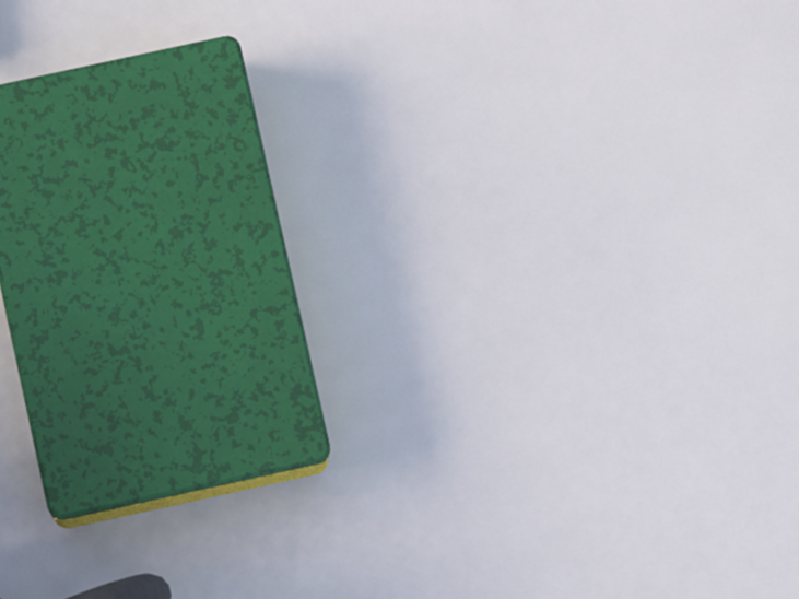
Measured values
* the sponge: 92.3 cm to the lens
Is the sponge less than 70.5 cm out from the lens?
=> No.
